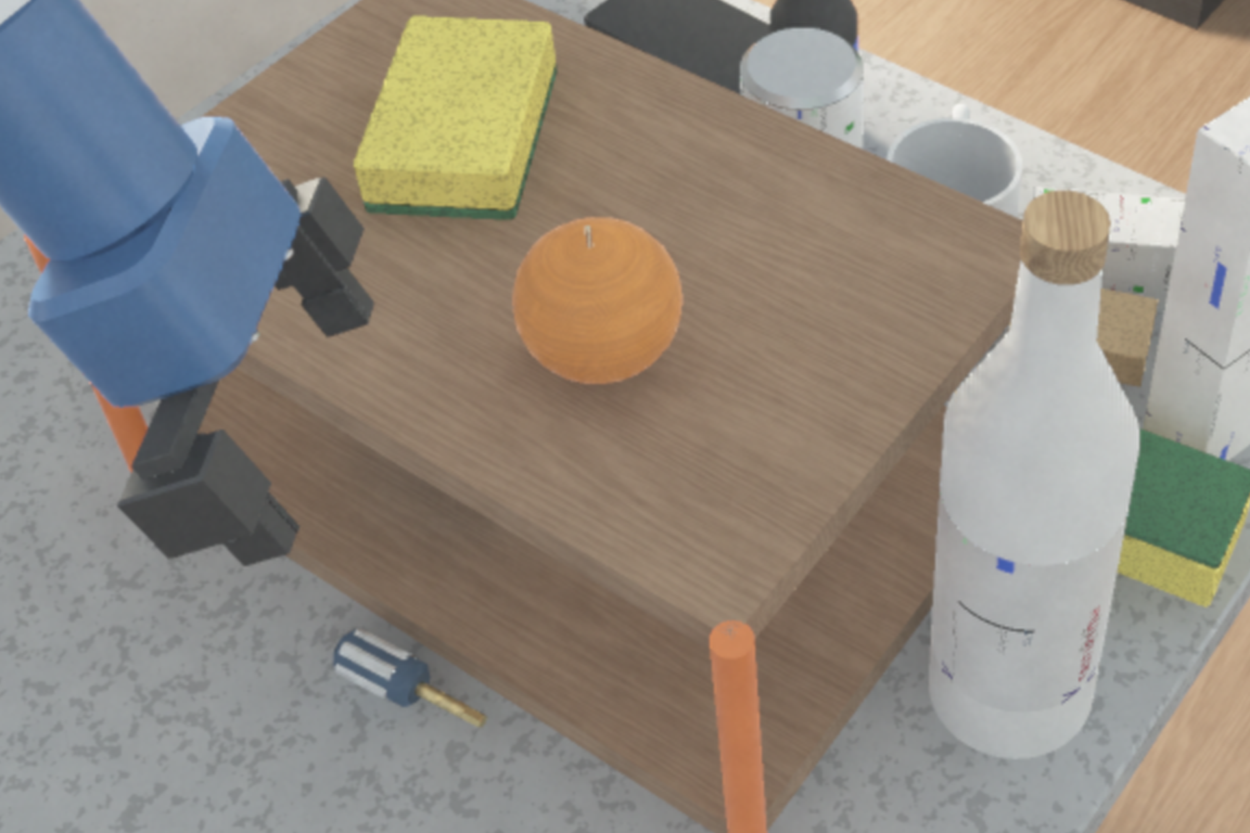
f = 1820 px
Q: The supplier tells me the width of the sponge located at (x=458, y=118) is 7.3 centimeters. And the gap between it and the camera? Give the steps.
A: Physical size ≈ 7.3 cm (your figure)
Opposite edges: (381, 96), (536, 139)
Apparent size = √((536 − 381)² + (139 − 96)²) = 161 px
Depth = focal length × physical size ÷ apparent size = 1820 × 7.3 ÷ 161 = 82.5 cm
